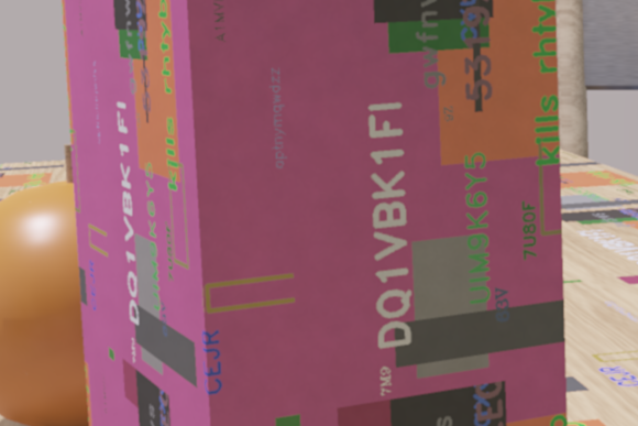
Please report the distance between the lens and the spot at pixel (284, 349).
Around 9.9 inches.

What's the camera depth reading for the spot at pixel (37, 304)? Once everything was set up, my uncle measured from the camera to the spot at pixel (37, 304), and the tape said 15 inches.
15 inches.

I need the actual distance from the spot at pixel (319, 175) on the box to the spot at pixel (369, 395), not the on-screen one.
Around 1.5 inches.

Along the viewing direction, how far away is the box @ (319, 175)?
Around 9.8 inches.

